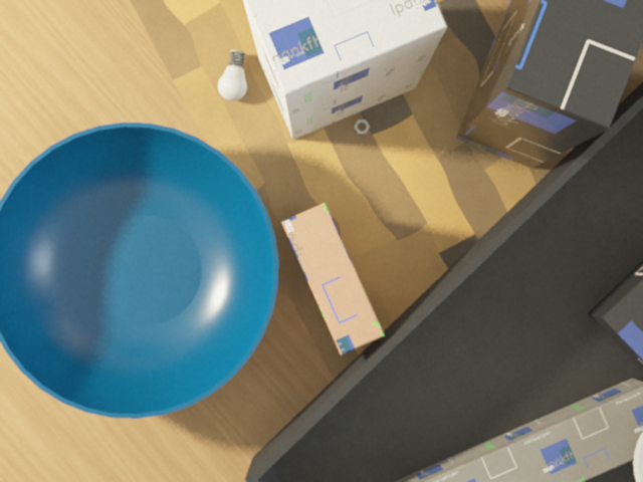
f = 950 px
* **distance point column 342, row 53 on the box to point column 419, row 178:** 18.8 cm
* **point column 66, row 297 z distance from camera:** 67.3 cm
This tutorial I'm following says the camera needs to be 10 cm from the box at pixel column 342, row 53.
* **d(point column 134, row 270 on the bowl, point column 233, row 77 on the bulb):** 15.5 cm
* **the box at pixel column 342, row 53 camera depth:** 51.8 cm
